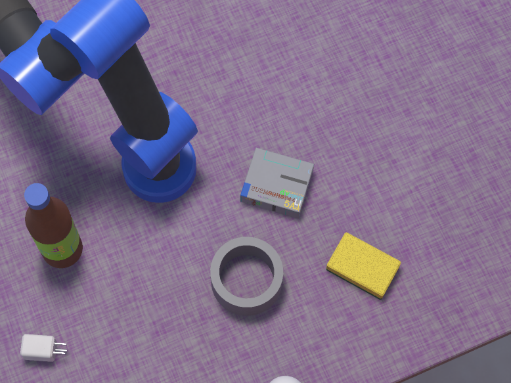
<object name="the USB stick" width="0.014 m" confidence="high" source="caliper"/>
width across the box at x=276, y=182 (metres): 0.09
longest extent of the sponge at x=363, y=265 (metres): 0.09
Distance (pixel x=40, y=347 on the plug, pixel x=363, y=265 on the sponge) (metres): 0.46
